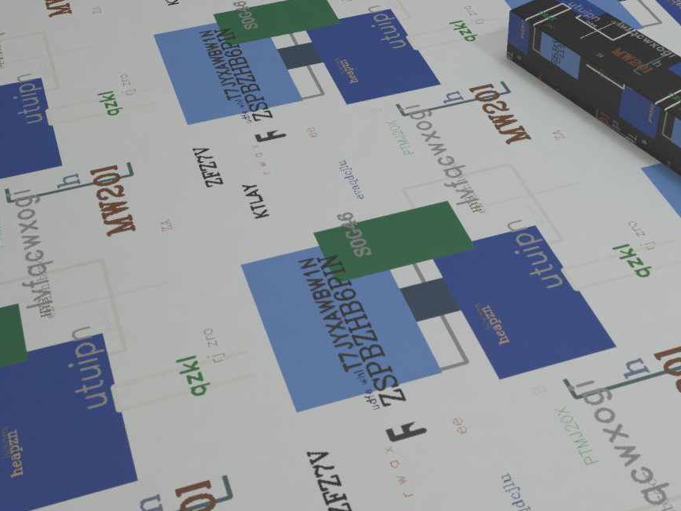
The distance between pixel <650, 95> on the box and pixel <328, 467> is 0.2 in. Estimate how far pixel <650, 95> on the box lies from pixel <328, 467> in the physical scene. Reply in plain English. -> 0.2 in can't be right. It looks like about 11.7 in.
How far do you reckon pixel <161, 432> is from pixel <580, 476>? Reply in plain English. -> Around 7.7 in.
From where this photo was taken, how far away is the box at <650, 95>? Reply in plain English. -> Close to 26.7 in.
